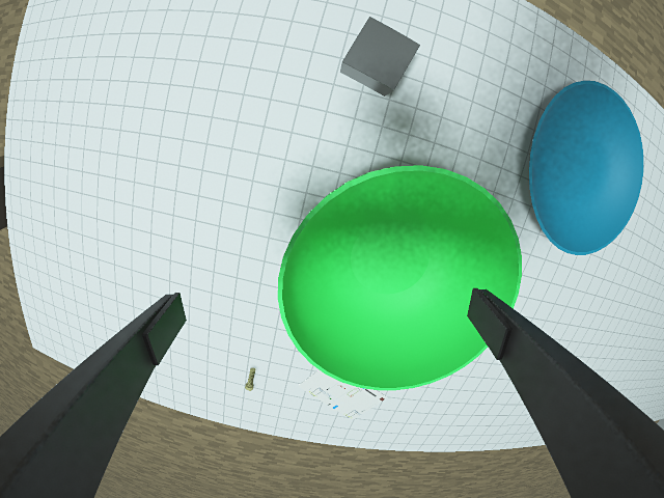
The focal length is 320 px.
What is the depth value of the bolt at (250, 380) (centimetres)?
31.3 cm.
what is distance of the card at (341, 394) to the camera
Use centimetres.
32.9 cm.
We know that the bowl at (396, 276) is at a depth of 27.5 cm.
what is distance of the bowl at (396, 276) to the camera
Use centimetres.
27.5 cm.
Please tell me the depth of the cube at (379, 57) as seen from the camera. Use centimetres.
18.2 cm.
